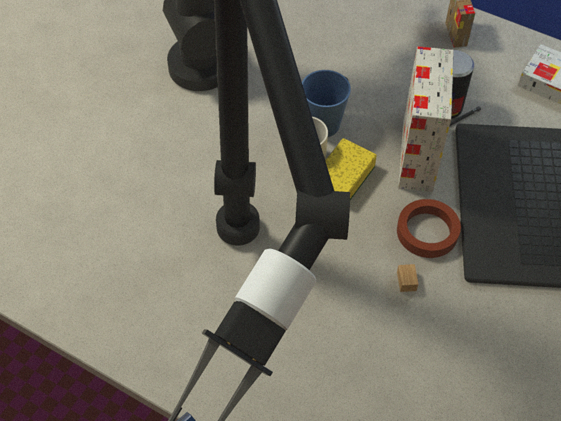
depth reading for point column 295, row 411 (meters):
1.36
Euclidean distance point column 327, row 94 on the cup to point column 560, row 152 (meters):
0.43
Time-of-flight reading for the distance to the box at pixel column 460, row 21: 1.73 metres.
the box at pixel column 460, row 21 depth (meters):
1.73
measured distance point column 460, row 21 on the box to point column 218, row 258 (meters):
0.67
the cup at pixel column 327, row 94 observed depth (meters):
1.65
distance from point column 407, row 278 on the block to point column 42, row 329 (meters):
0.59
